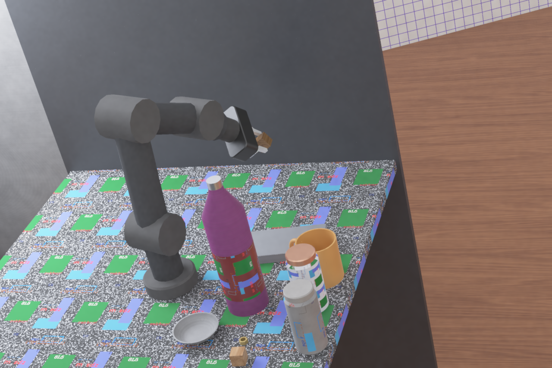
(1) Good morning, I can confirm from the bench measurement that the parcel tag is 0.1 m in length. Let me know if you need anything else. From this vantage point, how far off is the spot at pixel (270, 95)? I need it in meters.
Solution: 2.6
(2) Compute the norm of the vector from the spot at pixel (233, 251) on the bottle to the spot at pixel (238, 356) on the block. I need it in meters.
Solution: 0.2
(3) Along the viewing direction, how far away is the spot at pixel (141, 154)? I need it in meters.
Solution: 2.2
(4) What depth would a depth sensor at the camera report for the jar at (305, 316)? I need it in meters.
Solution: 2
